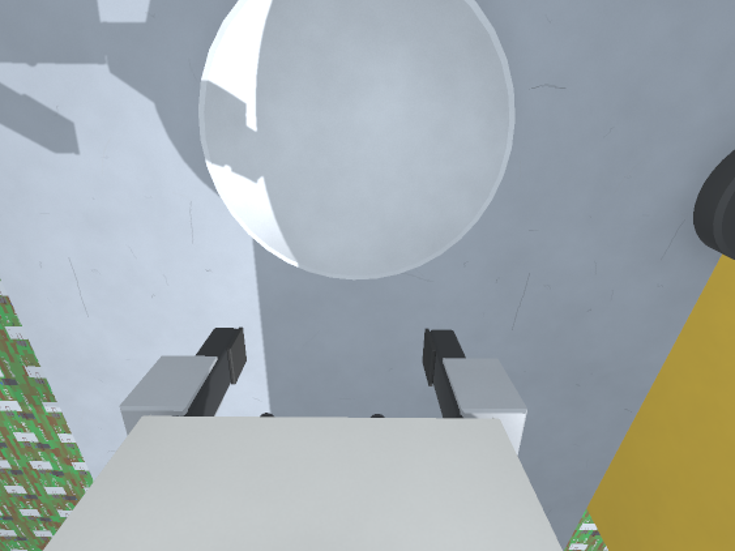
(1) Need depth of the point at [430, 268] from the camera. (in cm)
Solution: approximately 28.7 centimeters
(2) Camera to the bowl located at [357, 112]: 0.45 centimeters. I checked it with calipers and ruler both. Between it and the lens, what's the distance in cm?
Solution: Roughly 22.9 centimeters. The 0.45 centimeters figure must have the wrong number or unit.
